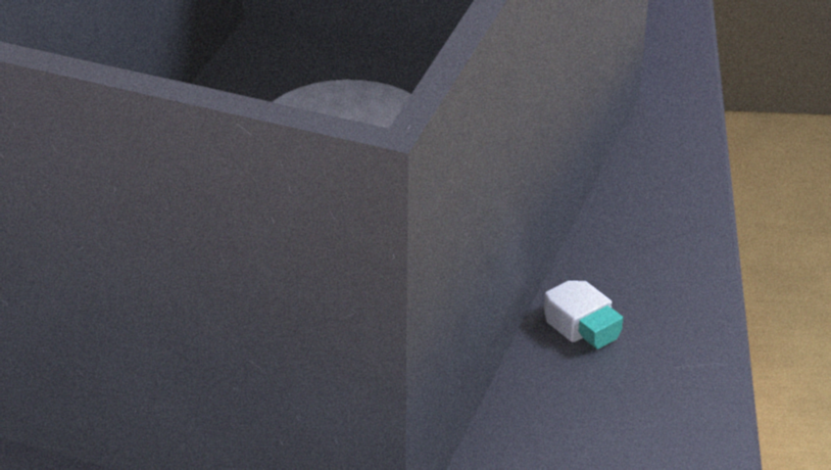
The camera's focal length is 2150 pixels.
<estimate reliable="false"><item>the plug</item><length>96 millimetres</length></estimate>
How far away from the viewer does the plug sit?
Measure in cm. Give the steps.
Real span: about 3.2 cm
Opposite edges: (550, 289), (614, 339)
Span in the image = sqrt((614 - 550)^2 + (339 - 289)^2) = 81 px
Distance from the camera = focal length * real span / span in the image = 2150 * 3.2 / 81 = 84.9 cm
